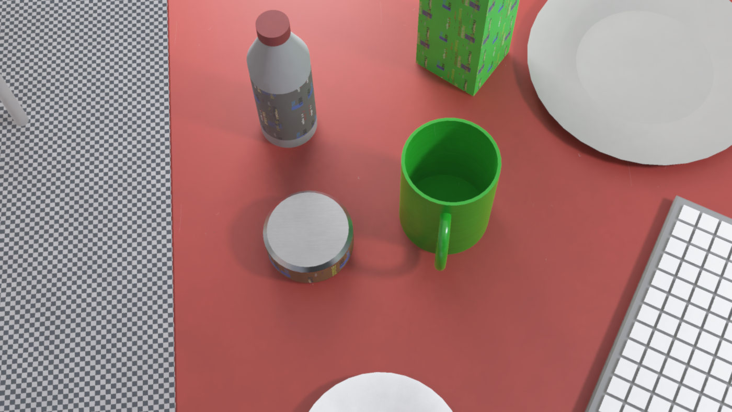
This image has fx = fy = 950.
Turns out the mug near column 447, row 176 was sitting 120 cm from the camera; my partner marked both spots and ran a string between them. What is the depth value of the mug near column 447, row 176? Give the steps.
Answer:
Depth = 120.0 cm, as given
There's nothing to calculate: the depth is 120.0 cm.
